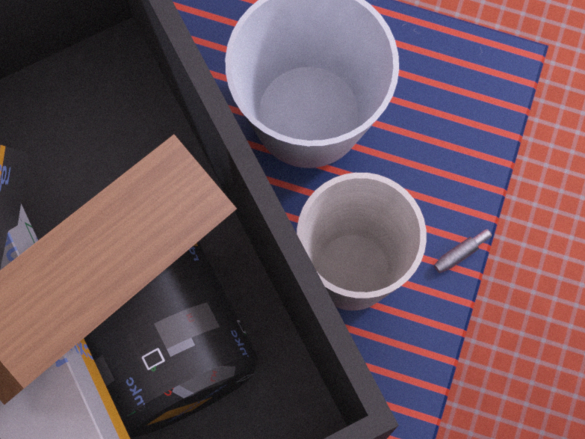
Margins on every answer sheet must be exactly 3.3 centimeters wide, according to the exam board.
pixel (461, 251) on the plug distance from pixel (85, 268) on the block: 24.1 centimeters
